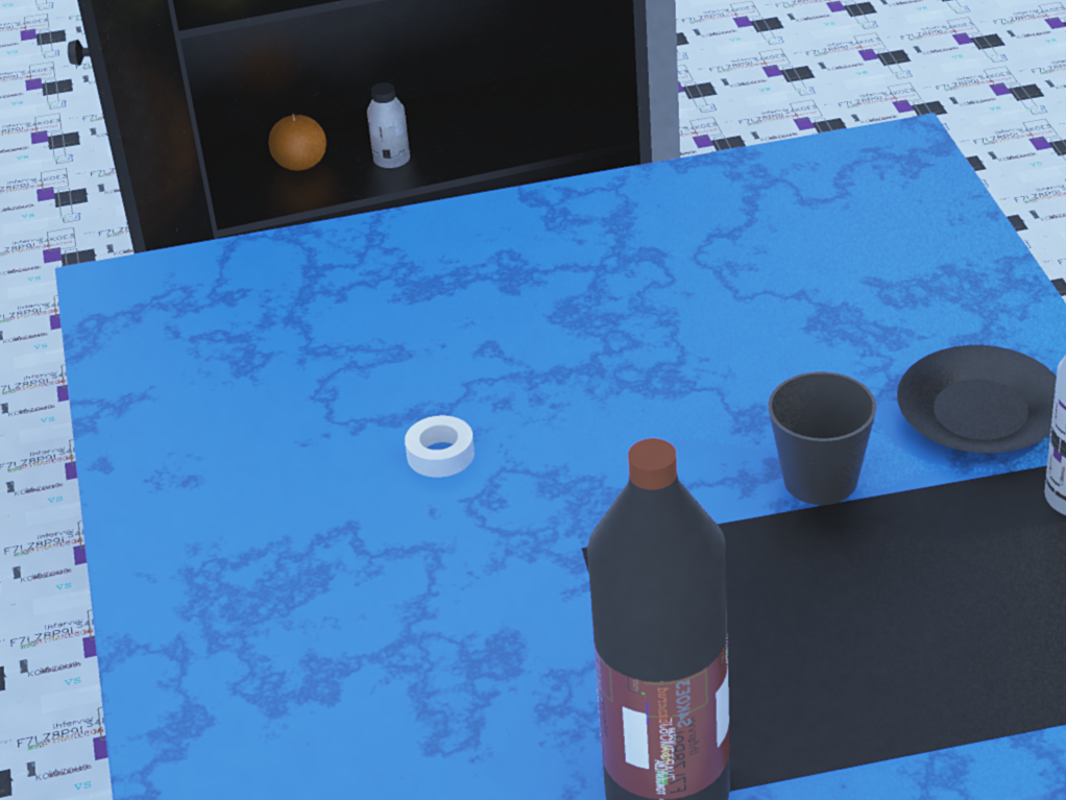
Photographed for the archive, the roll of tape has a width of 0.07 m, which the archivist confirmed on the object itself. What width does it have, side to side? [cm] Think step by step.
Actual span: about 7.0 cm (from the question)
No estimate is needed, so the answer is 7.0 cm.
